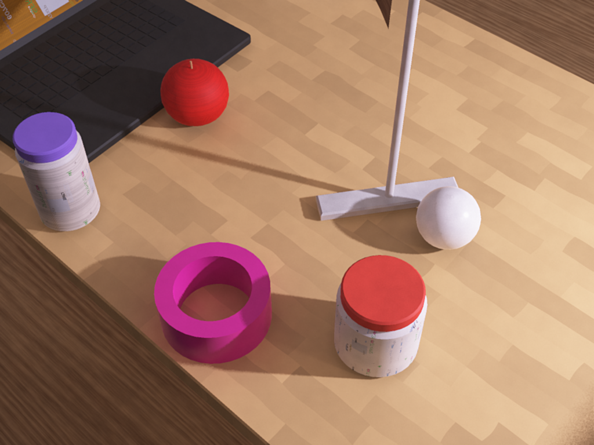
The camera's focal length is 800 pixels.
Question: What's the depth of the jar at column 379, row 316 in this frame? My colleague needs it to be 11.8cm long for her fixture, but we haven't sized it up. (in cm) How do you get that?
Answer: Real size ≈ 11.6 cm
Edge pixels: (376, 377), (384, 255)
Size in the image = √((384 − 376)² + (377 − 255)²) = 122 px
Distance from the camera = focal length × real size / size in the image = 800 × 11.6 / 122 = 76.1 cm
